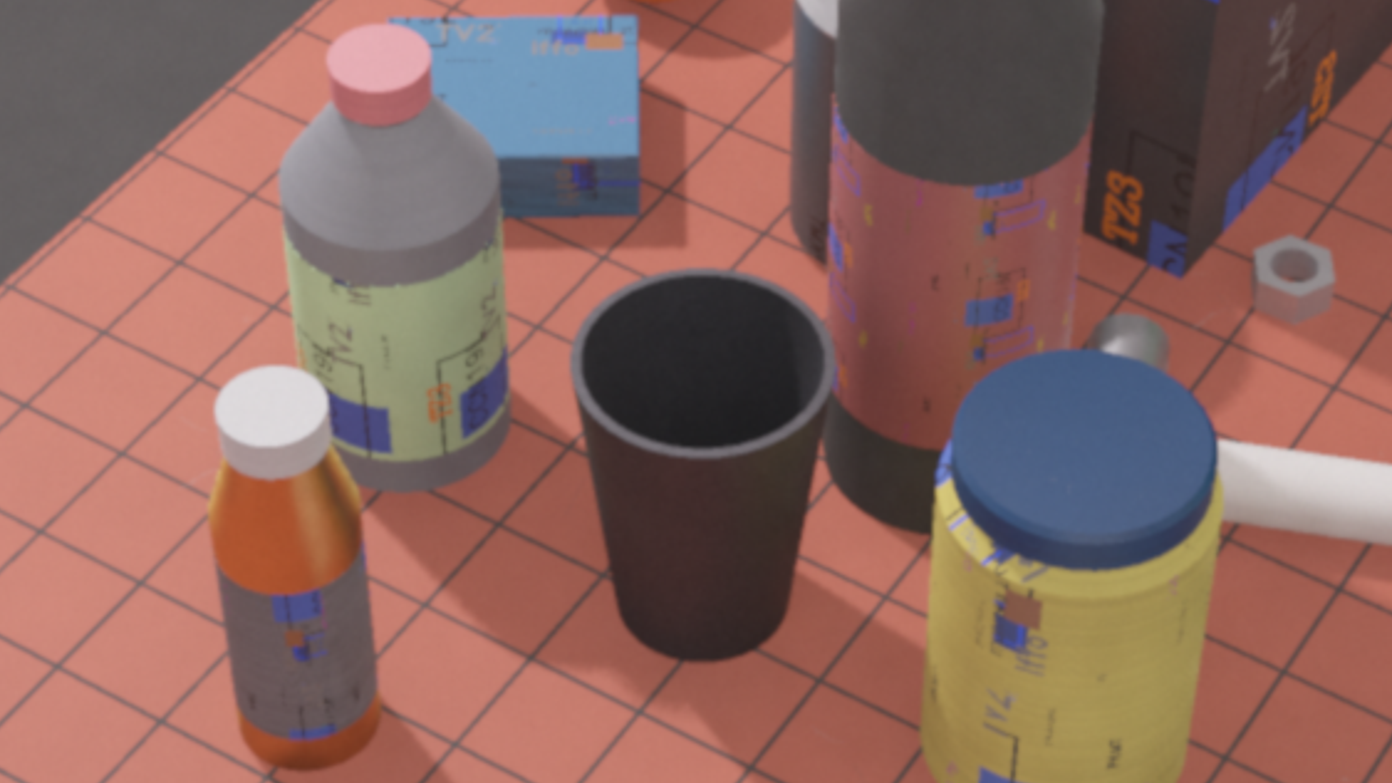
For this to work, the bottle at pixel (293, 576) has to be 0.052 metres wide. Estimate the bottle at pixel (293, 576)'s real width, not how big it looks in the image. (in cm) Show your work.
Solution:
Distance from the camera ≈ 100.6 cm
Opposite edges: (217, 577), (365, 560)
Size in pixels = √((365 − 217)² + (577 − 560)²) = 149 px
Focal length ≈ 3590 px
Real size = distance from the camera × size in pixels ÷ focal length = 100.6 × 149 ÷ 3590 = 4.2 cm
